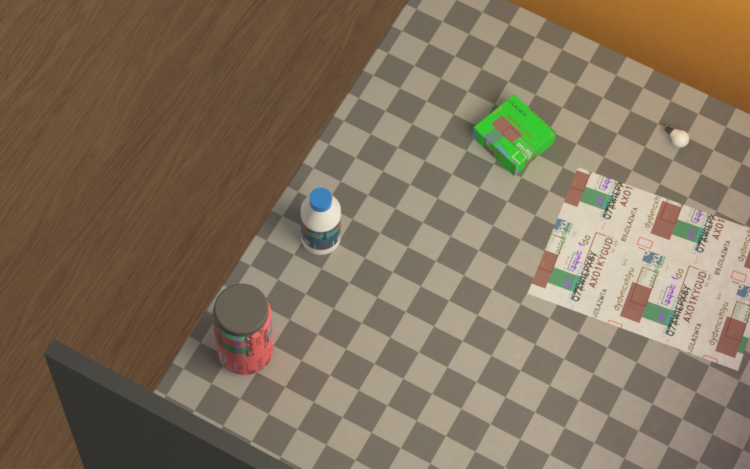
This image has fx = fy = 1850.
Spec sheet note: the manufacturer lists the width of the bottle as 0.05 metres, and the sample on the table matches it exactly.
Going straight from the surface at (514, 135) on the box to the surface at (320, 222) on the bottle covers 0.31 metres.
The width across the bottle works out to 0.05 metres.
